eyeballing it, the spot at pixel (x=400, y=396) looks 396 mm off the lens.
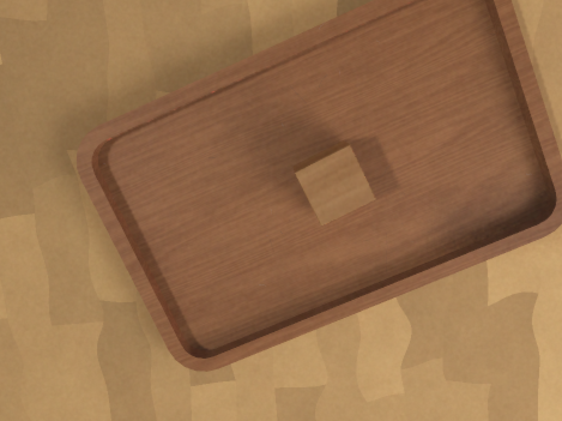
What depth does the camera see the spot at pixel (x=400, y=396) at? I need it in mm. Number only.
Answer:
335
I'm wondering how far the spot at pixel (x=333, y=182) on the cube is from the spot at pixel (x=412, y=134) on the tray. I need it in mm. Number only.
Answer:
56
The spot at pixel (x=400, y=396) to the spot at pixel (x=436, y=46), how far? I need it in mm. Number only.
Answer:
195
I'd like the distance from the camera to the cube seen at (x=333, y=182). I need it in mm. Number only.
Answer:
279
